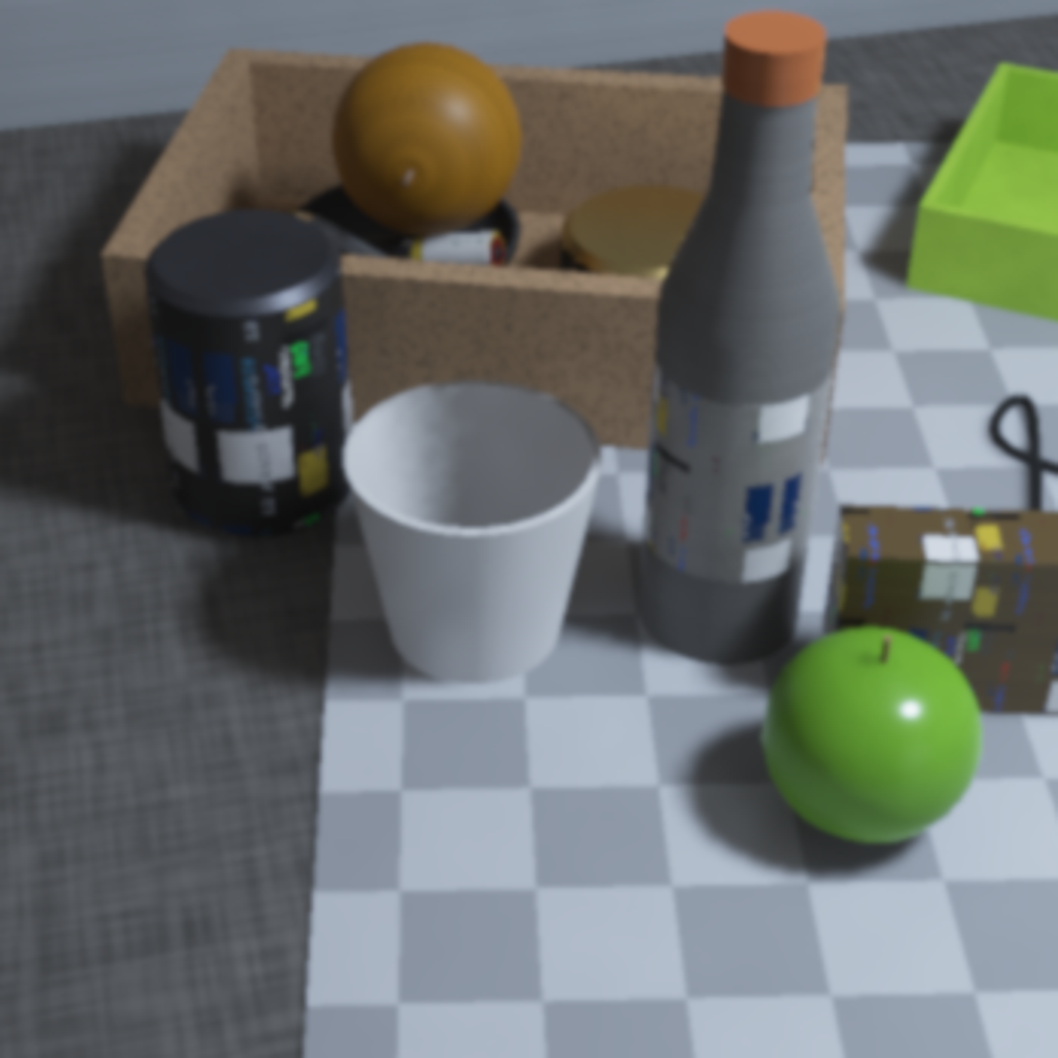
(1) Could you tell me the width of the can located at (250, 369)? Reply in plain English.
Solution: Width-wise, the can located at (250, 369) comes in at 7 centimeters.
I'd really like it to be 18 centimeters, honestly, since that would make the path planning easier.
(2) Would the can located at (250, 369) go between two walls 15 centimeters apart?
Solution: Yes
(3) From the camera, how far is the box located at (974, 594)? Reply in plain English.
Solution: Along the camera's viewing axis, the box located at (974, 594) is 62 centimeters out.
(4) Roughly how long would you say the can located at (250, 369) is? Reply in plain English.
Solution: The span of the can located at (250, 369) along its longest direction is 13 centimeters.
